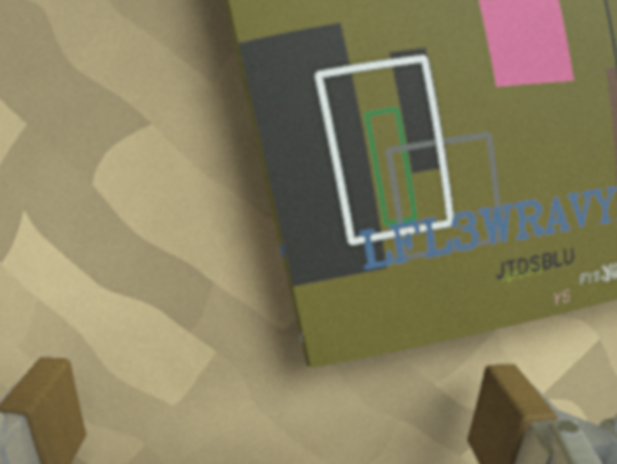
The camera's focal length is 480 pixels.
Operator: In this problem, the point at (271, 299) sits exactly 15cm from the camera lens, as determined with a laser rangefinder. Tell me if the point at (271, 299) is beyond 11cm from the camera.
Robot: Yes
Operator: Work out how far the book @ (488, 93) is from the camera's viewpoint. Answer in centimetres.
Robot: 12
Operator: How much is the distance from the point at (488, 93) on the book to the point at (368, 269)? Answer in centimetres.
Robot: 6
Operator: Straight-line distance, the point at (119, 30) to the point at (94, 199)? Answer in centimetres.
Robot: 5
